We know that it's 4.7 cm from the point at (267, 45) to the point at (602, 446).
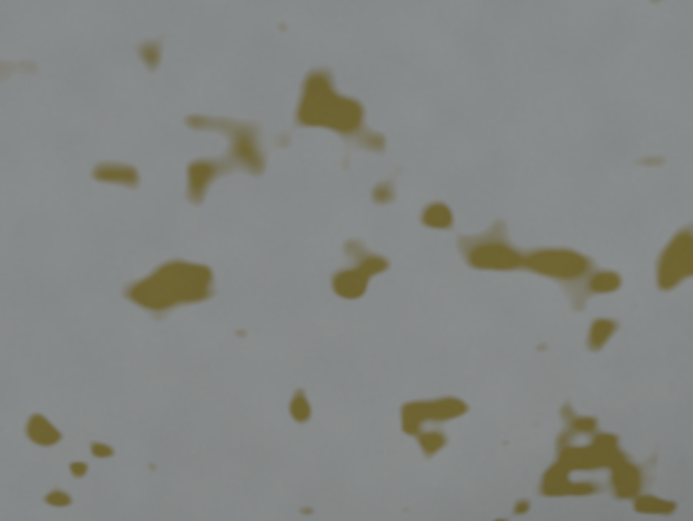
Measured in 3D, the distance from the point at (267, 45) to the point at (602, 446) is 4.7 cm.
